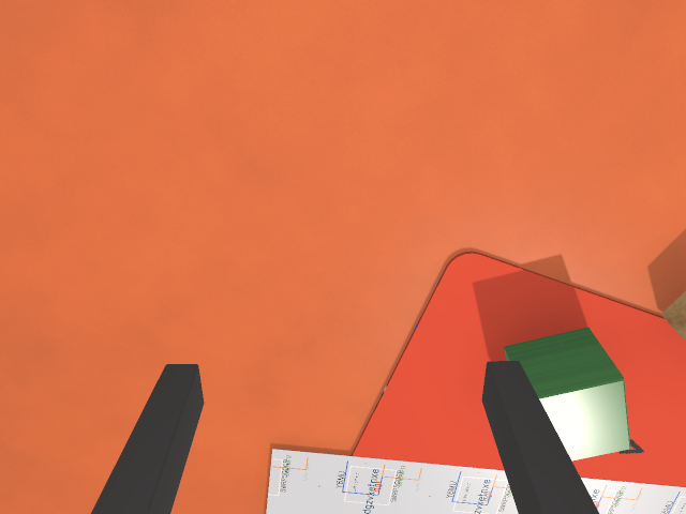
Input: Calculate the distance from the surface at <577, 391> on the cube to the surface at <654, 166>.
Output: about 9.8cm
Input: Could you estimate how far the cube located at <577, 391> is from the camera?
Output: about 24.1cm
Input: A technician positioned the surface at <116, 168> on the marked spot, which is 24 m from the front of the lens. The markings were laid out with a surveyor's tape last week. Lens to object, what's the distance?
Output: That 24 m doesn't fit this picture. I'd estimate 24.3cm.
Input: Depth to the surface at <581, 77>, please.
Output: about 22.8cm
